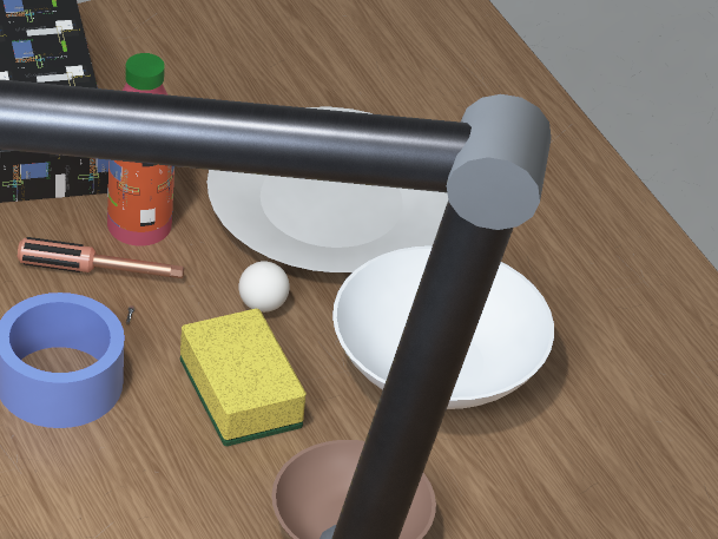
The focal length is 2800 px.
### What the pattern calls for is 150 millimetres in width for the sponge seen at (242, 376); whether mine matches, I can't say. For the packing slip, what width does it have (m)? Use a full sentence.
Measured across, the sponge seen at (242, 376) comes to 0.07 m.

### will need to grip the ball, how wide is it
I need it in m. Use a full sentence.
Measured across, the ball comes to 0.04 m.

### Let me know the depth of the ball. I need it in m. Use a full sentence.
The depth of the ball is 2.17 m.

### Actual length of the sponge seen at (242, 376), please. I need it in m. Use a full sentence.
The span of the sponge seen at (242, 376) along its longest direction is 0.1 m.

